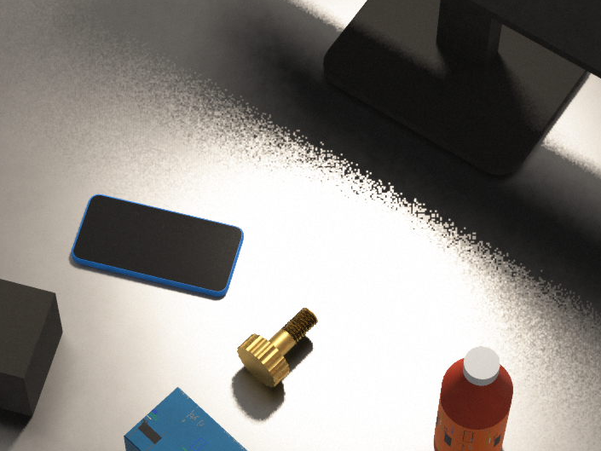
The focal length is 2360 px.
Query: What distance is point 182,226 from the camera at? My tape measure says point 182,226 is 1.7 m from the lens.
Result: 1.7 m
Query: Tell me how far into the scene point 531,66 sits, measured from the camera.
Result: 1.76 m
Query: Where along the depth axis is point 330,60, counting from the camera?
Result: 1.77 m
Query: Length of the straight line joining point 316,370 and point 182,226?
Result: 0.15 m
